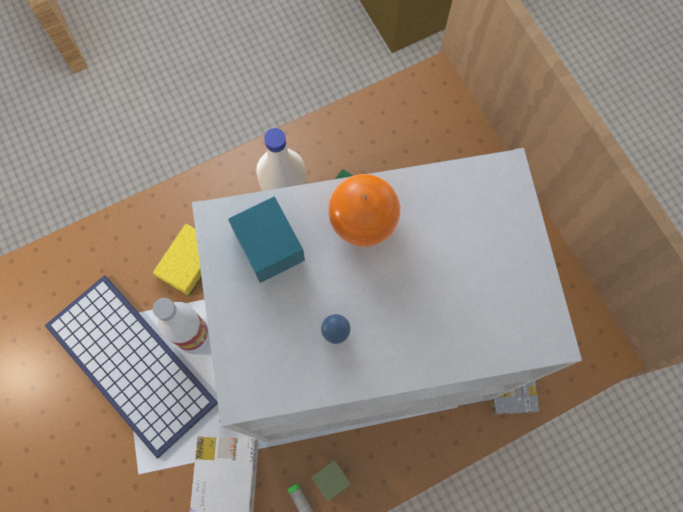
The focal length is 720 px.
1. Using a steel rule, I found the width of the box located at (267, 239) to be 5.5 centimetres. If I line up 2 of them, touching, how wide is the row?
Going by the figure you gave, it's 11 centimetres.
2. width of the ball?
3 centimetres
